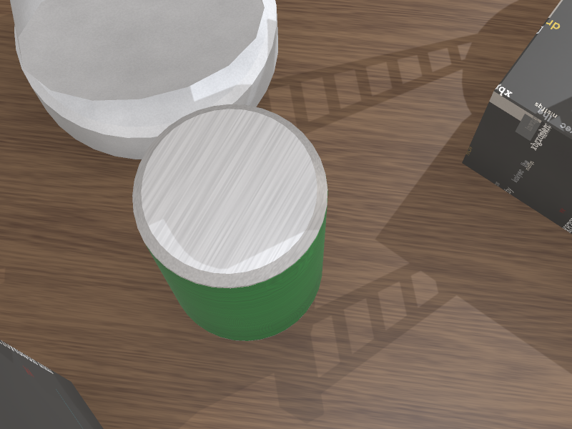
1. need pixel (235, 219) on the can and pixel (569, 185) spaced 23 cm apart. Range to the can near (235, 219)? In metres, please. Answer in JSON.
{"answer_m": 0.323}
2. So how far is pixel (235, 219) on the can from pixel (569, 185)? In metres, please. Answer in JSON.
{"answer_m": 0.164}
